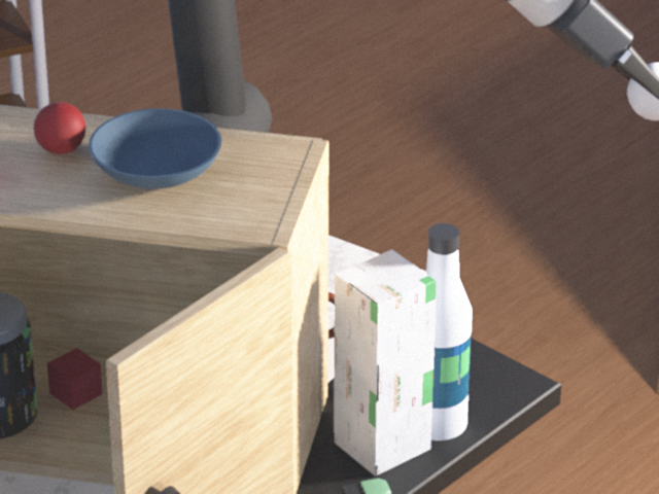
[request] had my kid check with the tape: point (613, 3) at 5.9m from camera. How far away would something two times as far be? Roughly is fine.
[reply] 11.8m
